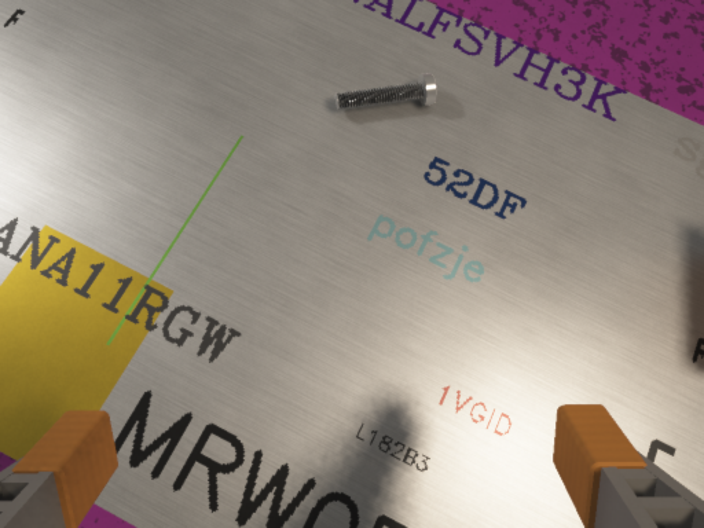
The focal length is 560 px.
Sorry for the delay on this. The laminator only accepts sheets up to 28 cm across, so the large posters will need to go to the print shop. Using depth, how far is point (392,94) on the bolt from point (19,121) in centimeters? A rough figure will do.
13 cm.

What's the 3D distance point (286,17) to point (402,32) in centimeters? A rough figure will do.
5 cm.

